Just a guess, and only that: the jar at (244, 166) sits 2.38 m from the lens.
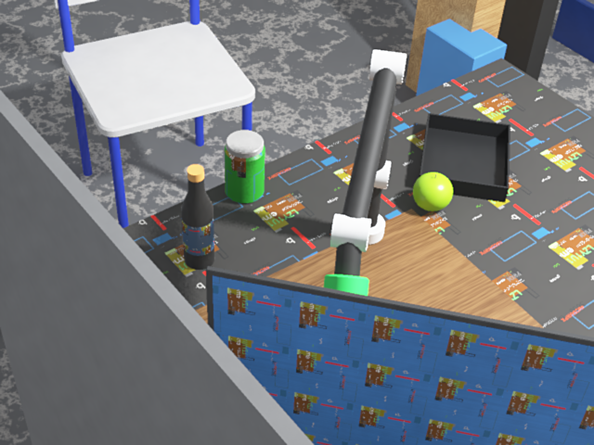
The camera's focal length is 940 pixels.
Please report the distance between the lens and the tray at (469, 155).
Approx. 2.12 m.
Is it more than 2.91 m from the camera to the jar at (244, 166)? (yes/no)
No.
